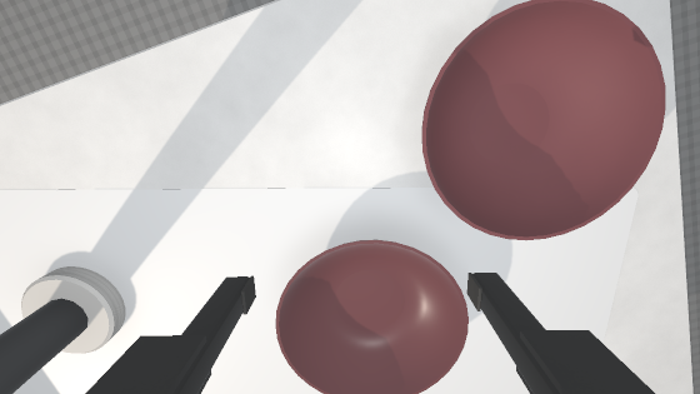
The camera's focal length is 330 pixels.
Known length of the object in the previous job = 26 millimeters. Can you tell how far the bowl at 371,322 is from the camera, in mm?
The depth is 343 millimeters.
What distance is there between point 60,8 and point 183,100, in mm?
Somewhere around 1216 millimeters.
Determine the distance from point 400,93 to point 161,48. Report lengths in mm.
About 203 millimeters, straight-line.
